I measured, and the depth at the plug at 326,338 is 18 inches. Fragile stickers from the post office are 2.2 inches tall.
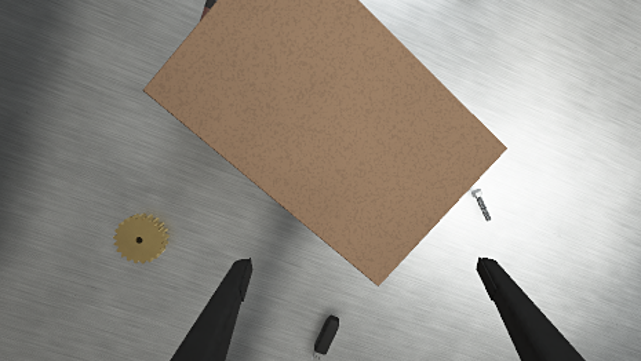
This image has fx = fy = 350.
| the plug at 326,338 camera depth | 18 inches |
